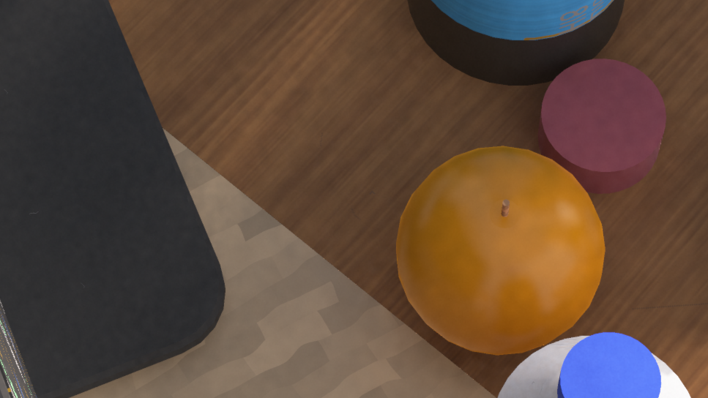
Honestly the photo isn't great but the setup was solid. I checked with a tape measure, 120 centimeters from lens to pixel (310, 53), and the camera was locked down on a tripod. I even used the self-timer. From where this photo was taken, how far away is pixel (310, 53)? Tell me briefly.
120 centimeters.

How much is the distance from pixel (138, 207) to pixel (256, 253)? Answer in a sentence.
I get 6.1 centimeters.

